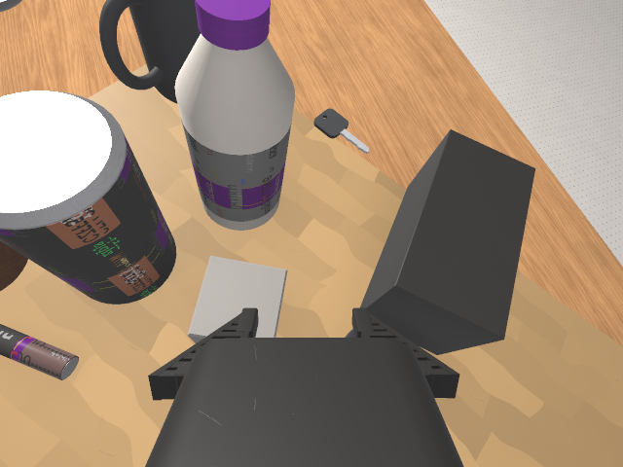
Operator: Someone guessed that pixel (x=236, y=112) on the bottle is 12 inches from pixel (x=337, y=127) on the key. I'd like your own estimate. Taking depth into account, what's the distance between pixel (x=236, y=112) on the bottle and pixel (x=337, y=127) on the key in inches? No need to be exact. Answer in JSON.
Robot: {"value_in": 7}
